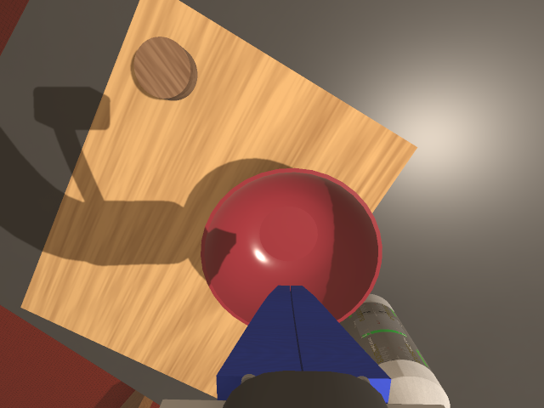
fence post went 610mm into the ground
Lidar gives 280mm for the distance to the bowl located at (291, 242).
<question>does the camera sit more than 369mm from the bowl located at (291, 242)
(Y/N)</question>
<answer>N</answer>
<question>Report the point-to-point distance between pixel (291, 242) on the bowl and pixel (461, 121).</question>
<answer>185mm</answer>
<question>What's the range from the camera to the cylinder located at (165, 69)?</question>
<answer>228mm</answer>
